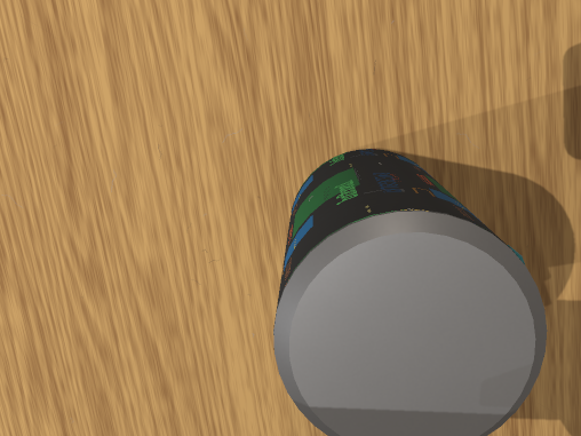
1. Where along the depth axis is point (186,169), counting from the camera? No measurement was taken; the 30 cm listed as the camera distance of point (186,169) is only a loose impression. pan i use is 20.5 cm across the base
The camera sees point (186,169) at a depth of 26.3 cm.
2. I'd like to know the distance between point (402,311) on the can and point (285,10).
The Euclidean distance from point (402,311) on the can to point (285,10) measures 14.9 cm.
